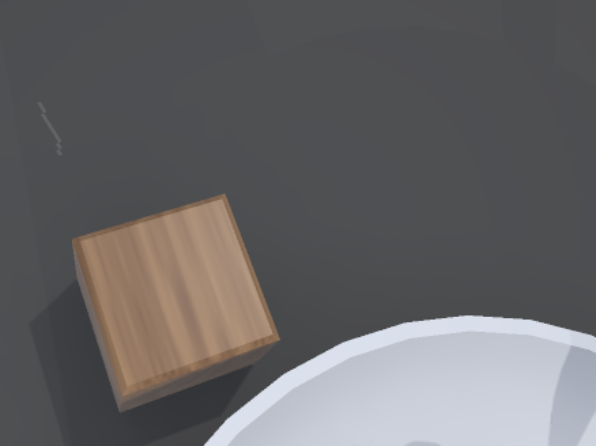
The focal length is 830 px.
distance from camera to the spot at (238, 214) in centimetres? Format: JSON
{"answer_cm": 18.8}
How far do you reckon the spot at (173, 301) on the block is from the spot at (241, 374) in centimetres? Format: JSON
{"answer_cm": 3.5}
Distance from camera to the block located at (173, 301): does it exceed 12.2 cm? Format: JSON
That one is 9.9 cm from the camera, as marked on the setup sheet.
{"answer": false}
